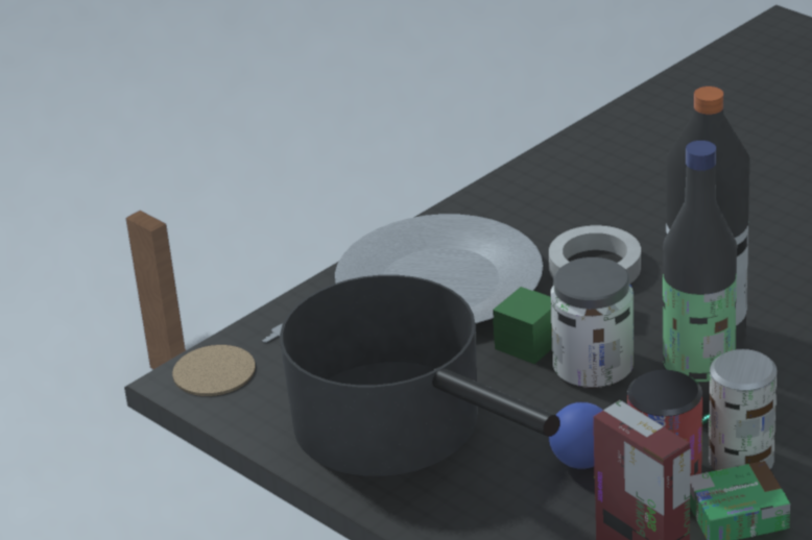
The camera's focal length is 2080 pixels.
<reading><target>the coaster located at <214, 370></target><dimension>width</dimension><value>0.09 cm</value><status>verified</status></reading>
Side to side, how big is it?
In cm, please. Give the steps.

0.09 cm can't be right, so I'll go by the picture.
Depth ≈ 226.4 cm
Edges: (173, 370), (254, 370)
Size in the image = 254 − 173 = 81 px
Real size = depth × size in the image ÷ focal length = 226.4 × 81 ÷ 2080 = 8.8 cm
